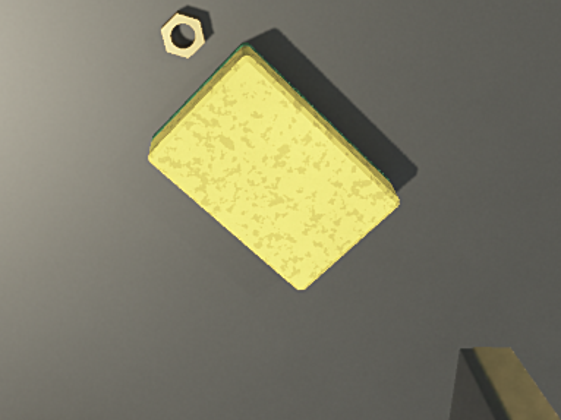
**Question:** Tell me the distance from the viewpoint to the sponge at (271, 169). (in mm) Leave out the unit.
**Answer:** 369

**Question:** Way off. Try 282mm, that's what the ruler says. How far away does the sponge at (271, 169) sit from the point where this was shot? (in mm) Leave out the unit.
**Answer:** 282

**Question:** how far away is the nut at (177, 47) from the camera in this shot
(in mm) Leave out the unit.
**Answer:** 279

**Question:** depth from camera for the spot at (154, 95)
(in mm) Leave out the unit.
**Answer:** 291

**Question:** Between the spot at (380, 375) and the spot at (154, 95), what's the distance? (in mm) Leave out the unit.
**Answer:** 139

